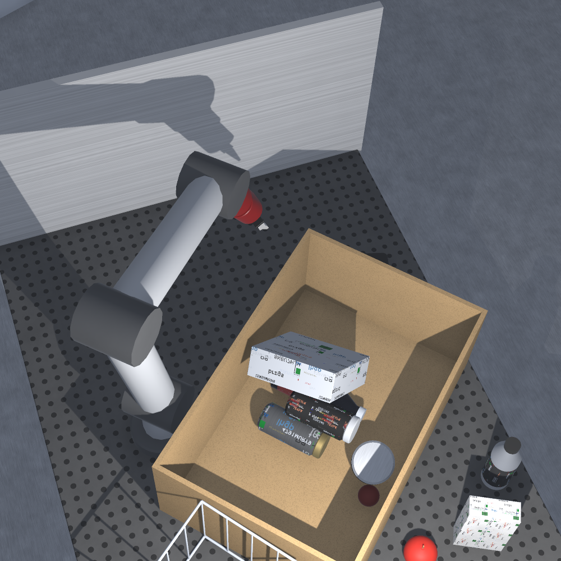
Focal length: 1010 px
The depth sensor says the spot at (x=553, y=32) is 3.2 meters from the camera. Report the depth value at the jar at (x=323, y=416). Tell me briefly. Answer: It's 1.66 meters away.
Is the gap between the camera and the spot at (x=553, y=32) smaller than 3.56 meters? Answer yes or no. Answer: Yes
